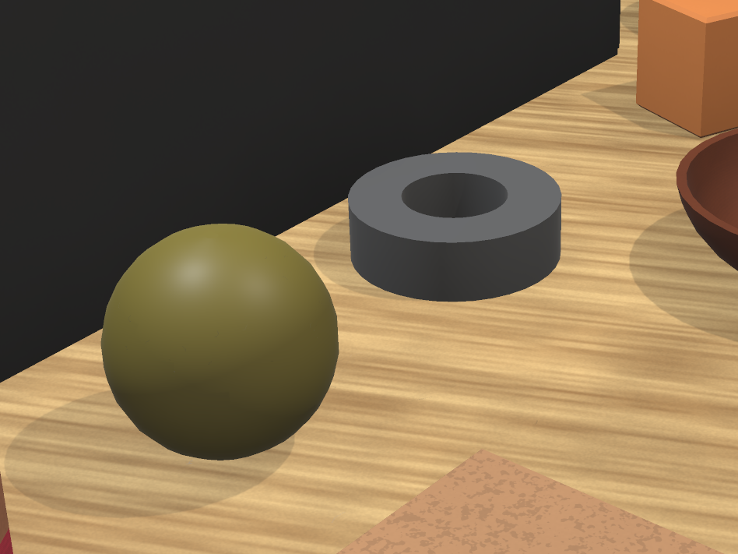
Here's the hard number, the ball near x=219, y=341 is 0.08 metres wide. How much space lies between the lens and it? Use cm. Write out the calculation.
Actual span ~ 8.0 cm, as given
Opposite edges: (100, 342), (338, 342)
Span in pixels = 338 - 100 = 238 px
Focal length ~ 1660 px
Depth = focal length * actual span / span in pixels = 1660 * 8.0 / 238 = 55.8 cm
